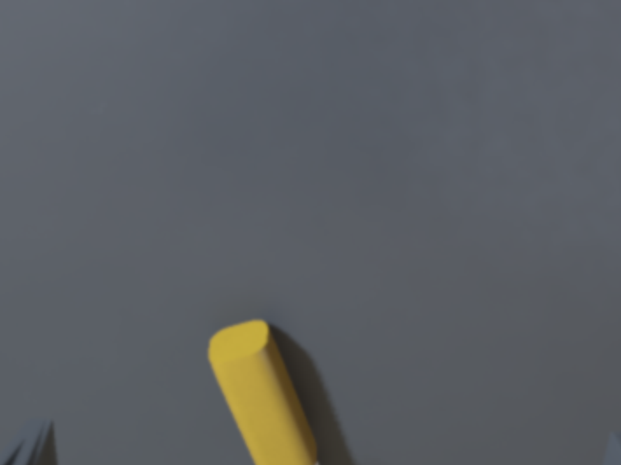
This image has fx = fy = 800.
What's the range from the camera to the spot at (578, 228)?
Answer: Approx. 0.186 m
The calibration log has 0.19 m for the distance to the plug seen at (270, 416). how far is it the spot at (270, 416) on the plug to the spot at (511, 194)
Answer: Approx. 0.075 m
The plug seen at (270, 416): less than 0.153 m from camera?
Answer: No
